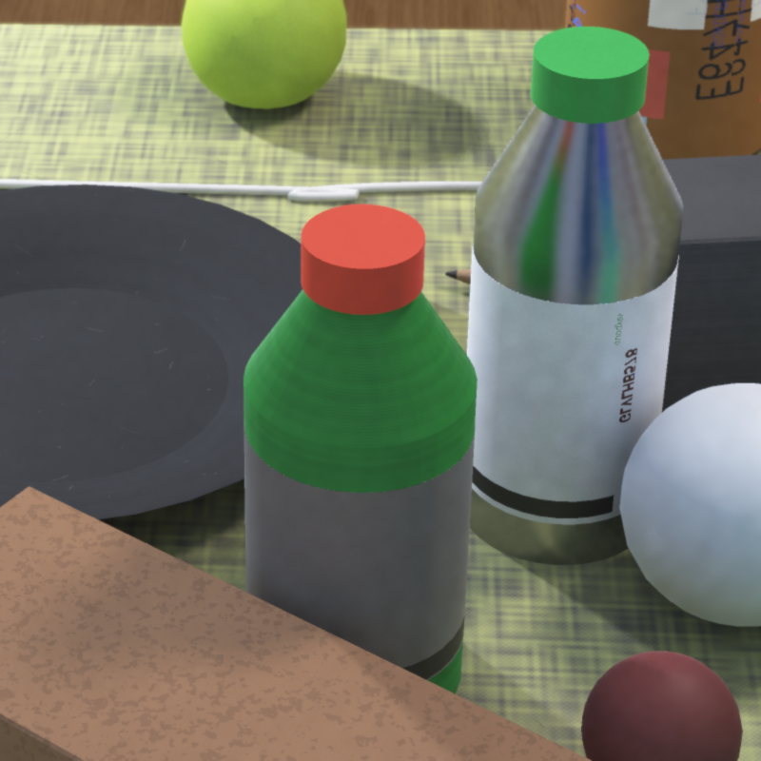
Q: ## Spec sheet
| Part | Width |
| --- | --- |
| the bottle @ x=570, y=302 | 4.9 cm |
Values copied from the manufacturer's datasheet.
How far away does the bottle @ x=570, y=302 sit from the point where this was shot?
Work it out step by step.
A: Physical size = 4.9 cm (given)
Opposite edges: (471, 285), (673, 305)
Size in pixels = √((673 - 471)² + (305 - 285)²) = 203 px
Focal length ≈ 2390 px
Depth = focal length · physical size / size in pixels = 2390 · 4.9 / 203 = 57.7 cm
